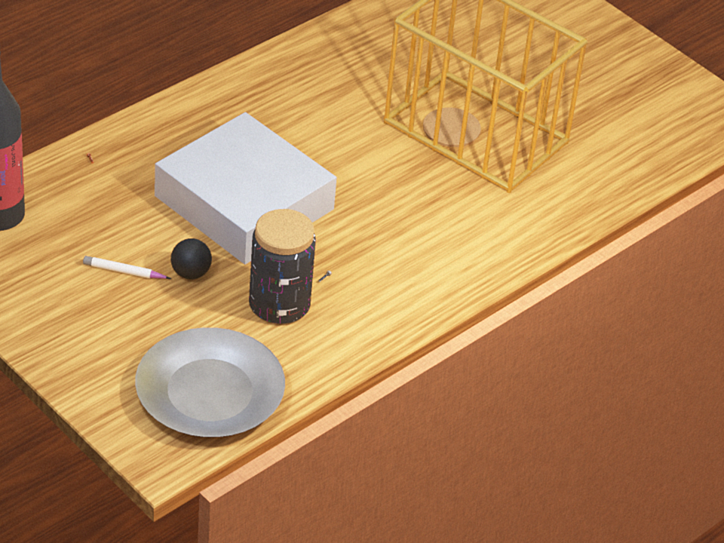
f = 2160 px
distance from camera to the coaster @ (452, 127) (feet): 10.7
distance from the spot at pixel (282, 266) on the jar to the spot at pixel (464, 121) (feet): 1.4
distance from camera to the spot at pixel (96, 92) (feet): 14.8
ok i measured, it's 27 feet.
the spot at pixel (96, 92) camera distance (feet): 27
